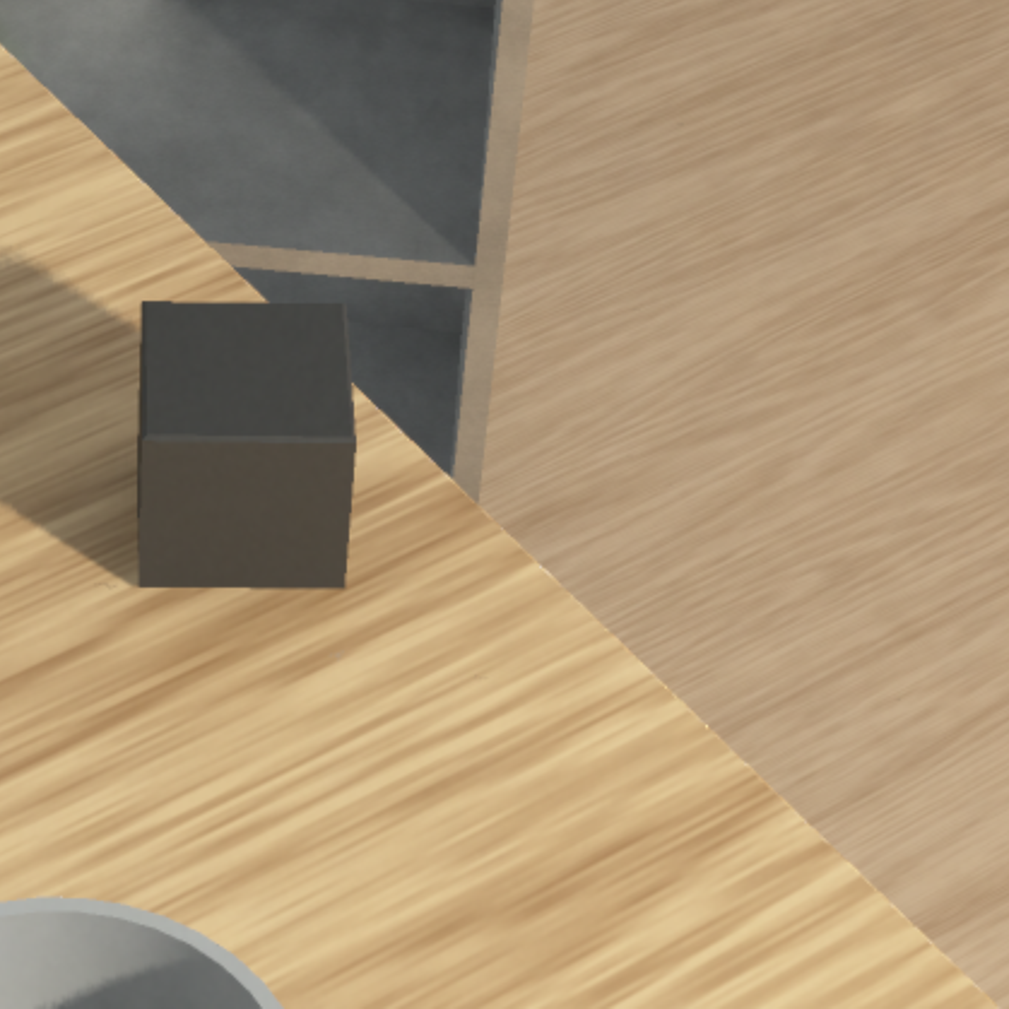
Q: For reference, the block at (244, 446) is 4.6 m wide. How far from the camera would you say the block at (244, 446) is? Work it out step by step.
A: 4.6 m can't be right, so I'll go by the picture.
Real span ≈ 4.6 cm
Opposite edges: (138, 443), (354, 446)
Span in the image = sqrt((354 - 138)^2 + (446 - 443)^2) = 216 px
Focal length ≈ 3600 px
Distance = focal length * real span / span in the image = 3600 * 4.6 / 216 = 76.7 cm
